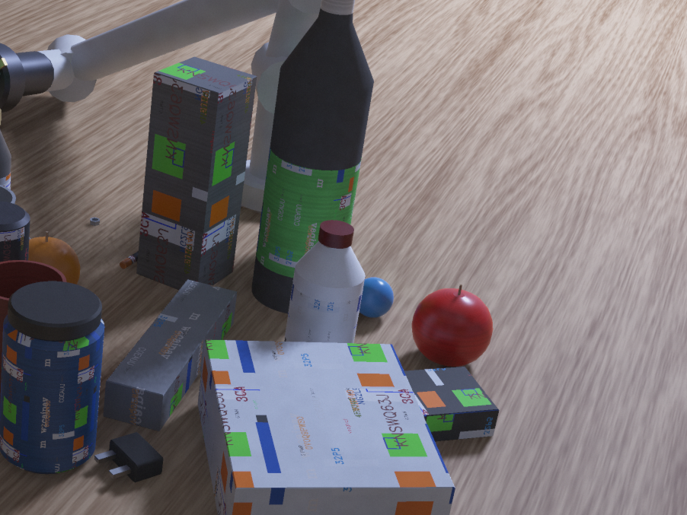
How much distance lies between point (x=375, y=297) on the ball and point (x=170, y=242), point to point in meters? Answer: 0.207
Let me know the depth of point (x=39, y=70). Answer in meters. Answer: 1.585
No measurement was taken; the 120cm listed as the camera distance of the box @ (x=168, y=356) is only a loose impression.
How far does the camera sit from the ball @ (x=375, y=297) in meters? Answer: 1.295
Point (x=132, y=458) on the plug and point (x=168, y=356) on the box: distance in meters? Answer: 0.127
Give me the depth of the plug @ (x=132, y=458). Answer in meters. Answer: 1.027
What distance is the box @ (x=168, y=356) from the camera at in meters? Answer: 1.131
